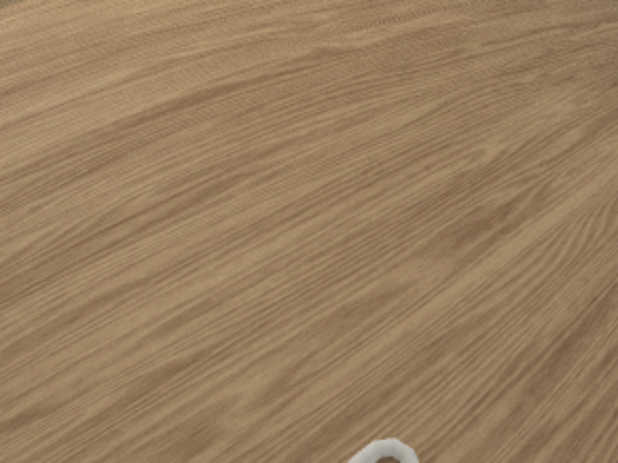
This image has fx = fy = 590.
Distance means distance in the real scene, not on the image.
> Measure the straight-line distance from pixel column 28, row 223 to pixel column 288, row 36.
Pixel column 28, row 223 and pixel column 288, row 36 are 20.4 centimeters apart.
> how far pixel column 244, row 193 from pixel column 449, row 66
The straight-line distance between pixel column 244, row 193 and pixel column 449, row 66 is 18.6 centimeters.
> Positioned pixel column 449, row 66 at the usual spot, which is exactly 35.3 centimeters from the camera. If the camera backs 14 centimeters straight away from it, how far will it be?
That comes to 49.3 centimeters.
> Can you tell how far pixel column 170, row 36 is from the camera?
The camera sees pixel column 170, row 36 at a depth of 33.1 centimeters.
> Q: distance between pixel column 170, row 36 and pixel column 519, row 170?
As the crow flies, pixel column 170, row 36 to pixel column 519, row 170 is 21 centimeters.
